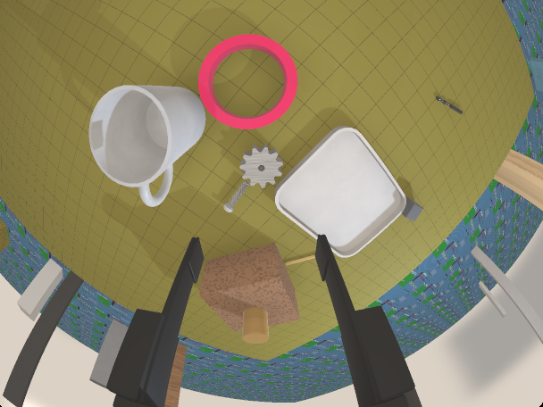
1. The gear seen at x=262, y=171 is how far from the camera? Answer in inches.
9.1 in.
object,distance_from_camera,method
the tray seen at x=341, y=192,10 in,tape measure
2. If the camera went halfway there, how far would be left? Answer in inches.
5 in.
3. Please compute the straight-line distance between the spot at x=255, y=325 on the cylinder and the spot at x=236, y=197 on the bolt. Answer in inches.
6.2 in.
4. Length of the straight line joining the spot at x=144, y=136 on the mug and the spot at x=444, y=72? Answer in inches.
15.1 in.
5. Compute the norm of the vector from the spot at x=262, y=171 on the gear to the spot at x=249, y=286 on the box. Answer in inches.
5.2 in.
